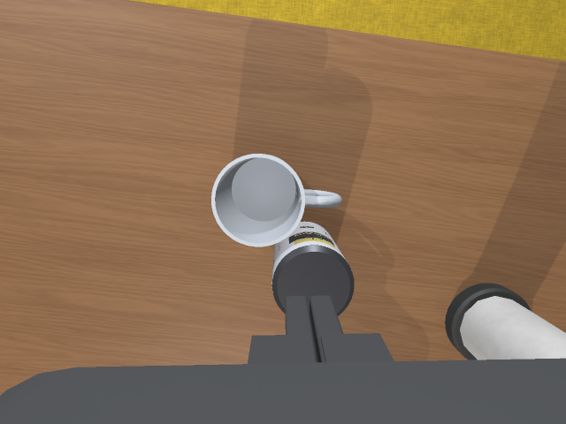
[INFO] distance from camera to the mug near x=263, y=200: 41.3 cm.
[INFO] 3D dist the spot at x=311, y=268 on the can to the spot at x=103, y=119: 27.3 cm.
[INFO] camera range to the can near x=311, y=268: 30.2 cm.
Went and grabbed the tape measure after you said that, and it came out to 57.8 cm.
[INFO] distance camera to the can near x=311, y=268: 57.8 cm.
